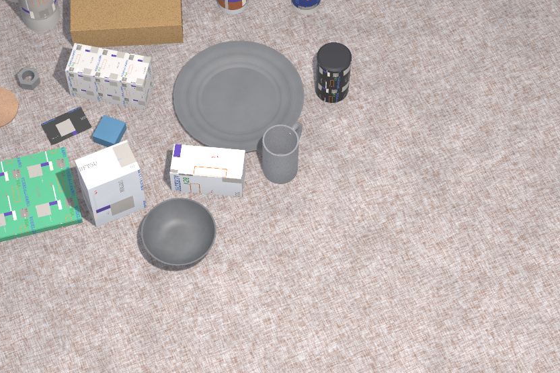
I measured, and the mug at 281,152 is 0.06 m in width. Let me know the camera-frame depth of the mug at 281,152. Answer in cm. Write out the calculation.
Actual span ~ 6.0 cm (as stated)
Edge pixels: (263, 153), (298, 153)
Span in pixels = 298 - 263 = 35 px
Focal length ~ 1400 px
Depth = focal length * actual span / span in pixels = 1400 * 6.0 / 35 = 240.0 cm
